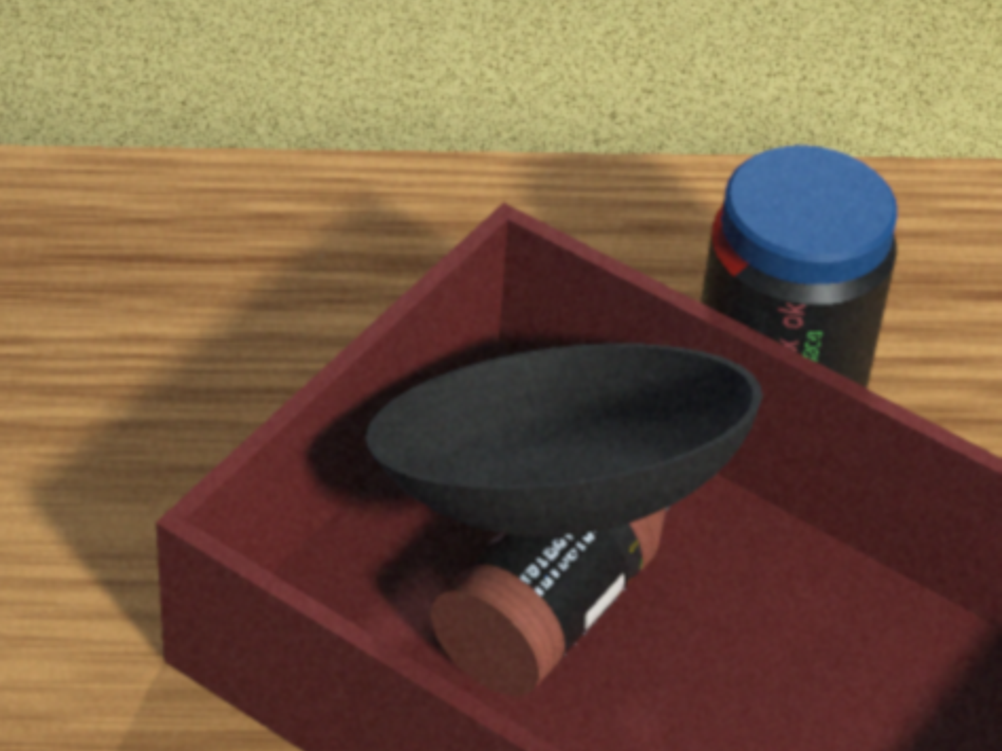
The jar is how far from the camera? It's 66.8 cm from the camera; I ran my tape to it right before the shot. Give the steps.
Depth = 66.8 cm (as stated)
No estimate is needed, so the answer is 66.8 cm.
